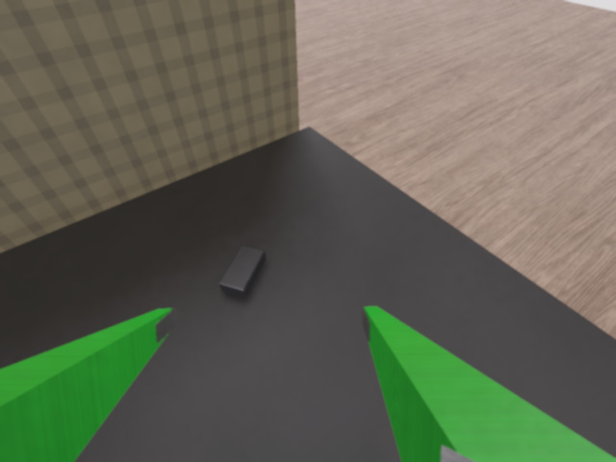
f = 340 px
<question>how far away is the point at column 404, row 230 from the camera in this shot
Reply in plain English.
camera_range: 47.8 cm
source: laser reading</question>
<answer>That's 47.8 cm.</answer>
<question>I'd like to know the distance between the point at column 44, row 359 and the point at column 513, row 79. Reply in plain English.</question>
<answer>It comes to 363.5 cm.</answer>
